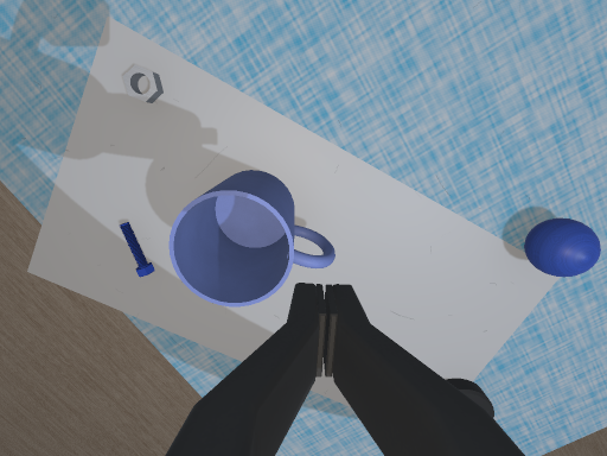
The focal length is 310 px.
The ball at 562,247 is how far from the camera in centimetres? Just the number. 27.7
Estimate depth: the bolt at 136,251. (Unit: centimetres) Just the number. 31
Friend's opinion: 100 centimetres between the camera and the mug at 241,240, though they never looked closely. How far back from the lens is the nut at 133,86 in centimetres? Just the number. 26.9
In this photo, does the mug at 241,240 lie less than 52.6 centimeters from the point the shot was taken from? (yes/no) Yes.
